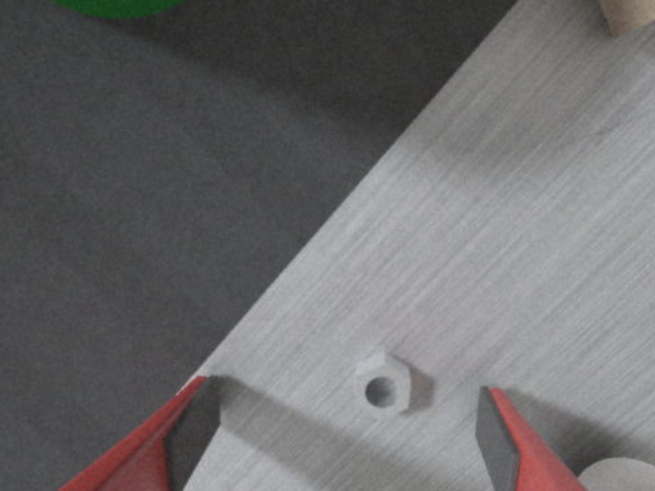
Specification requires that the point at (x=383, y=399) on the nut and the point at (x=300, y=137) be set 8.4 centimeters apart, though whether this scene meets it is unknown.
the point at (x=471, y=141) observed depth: 11.2 centimeters
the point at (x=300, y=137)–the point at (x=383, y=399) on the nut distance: 8.1 centimeters
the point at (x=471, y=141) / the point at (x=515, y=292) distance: 4.6 centimeters
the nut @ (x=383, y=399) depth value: 12.5 centimeters
